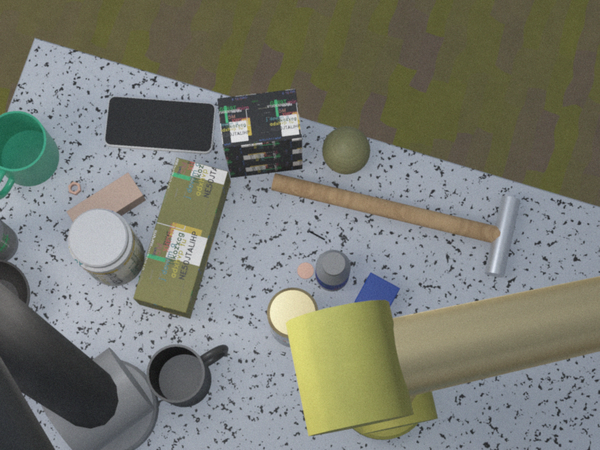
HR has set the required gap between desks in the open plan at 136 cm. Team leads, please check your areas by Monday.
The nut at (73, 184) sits 172 cm from the camera.
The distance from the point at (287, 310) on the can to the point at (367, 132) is 99 cm.
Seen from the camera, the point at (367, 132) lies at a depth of 250 cm.
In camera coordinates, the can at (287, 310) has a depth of 157 cm.
